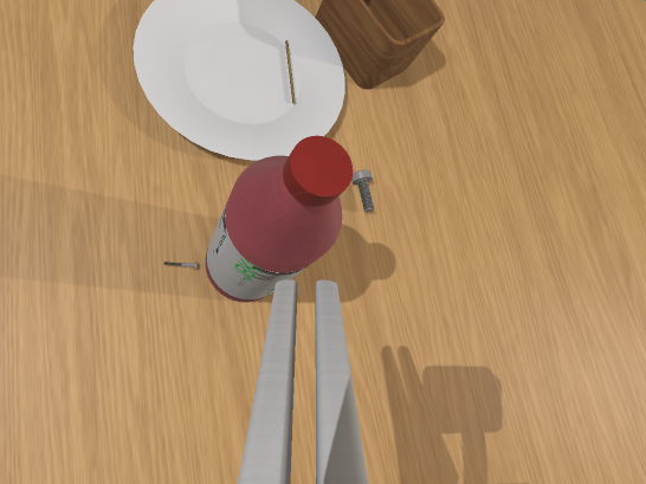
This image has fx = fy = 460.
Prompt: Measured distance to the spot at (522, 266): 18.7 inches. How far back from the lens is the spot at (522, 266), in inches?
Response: 18.7 inches.

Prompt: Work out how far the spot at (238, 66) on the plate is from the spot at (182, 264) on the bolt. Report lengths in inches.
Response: 7.6 inches.

